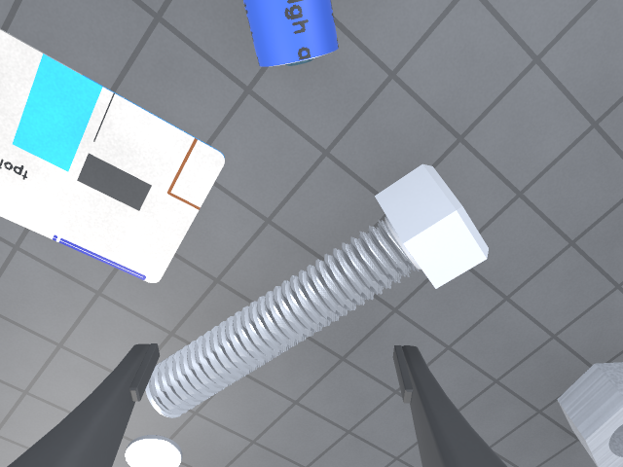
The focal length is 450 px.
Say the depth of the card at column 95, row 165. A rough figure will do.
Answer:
It's roughly 13 centimeters from the lens.
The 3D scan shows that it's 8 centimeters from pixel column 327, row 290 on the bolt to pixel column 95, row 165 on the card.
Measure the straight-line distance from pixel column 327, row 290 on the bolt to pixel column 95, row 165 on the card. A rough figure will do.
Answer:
It comes to 8 centimeters.
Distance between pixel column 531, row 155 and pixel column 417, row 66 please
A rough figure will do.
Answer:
5 centimeters
